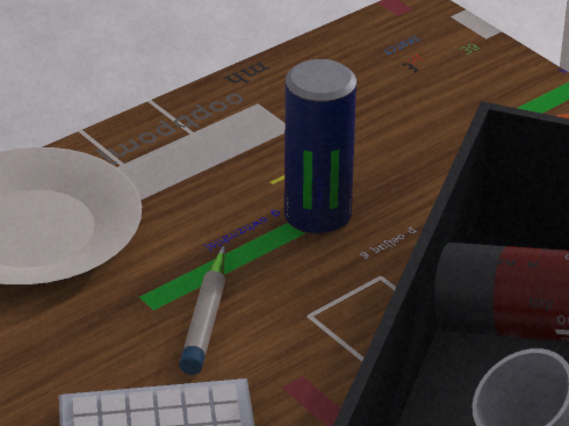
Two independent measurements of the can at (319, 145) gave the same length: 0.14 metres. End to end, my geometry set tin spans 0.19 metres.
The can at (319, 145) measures 0.05 metres across.
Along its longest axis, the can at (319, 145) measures 0.14 metres.
